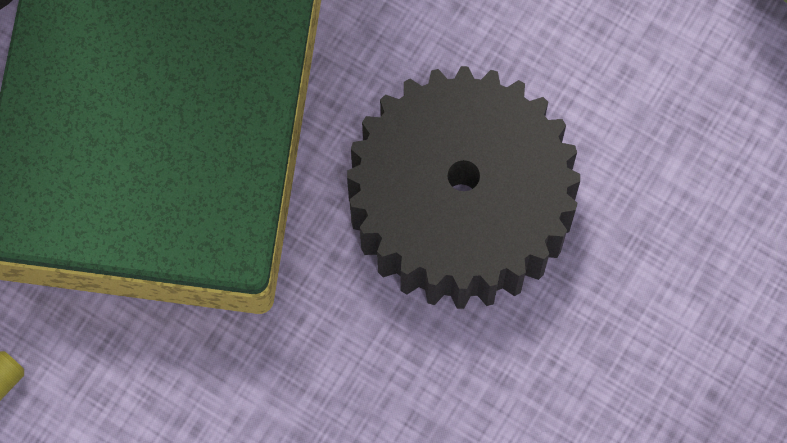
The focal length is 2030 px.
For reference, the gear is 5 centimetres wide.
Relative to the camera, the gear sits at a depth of 44 centimetres.
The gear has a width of 5 centimetres.
